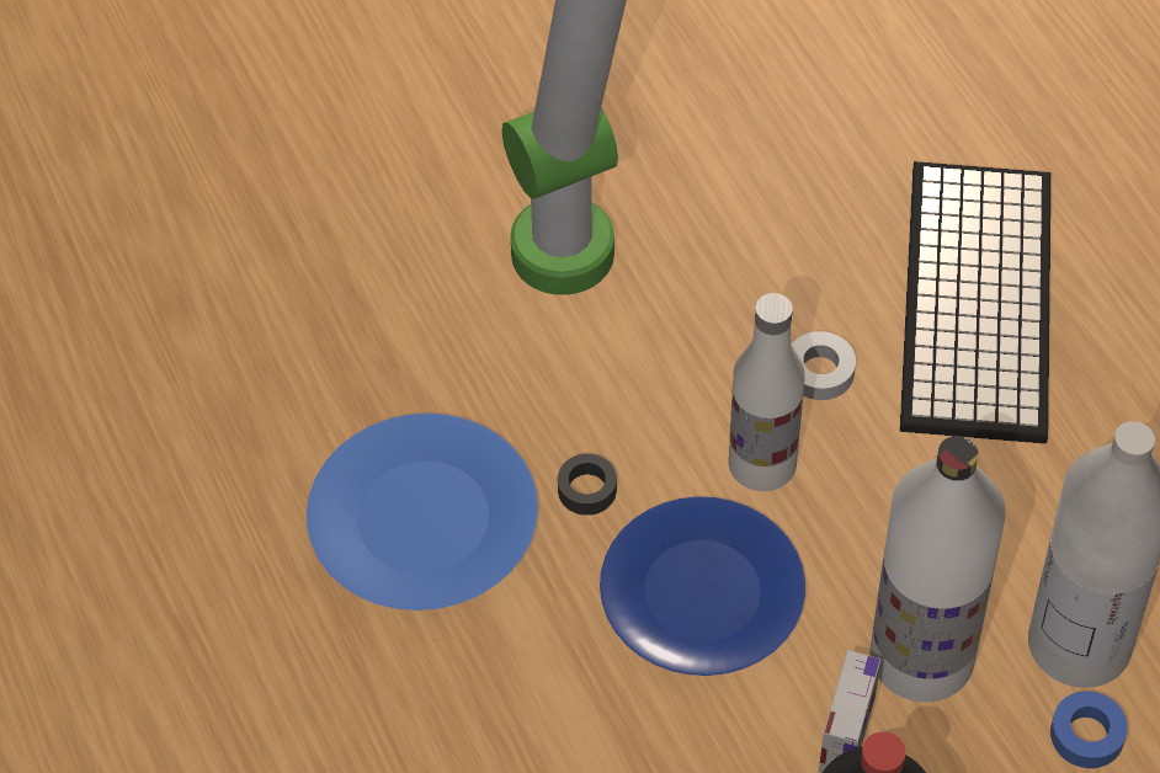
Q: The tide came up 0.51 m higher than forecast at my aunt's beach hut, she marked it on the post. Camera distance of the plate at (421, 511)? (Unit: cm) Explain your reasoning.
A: Actual size ≈ 19.7 cm
Opposite edges: (307, 512), (537, 512)
Apparent size = 537 - 307 = 230 px
Focal length ≈ 2770 px
Depth = focal length · actual size / apparent size = 2770 · 19.7 / 230 = 237.3 cm
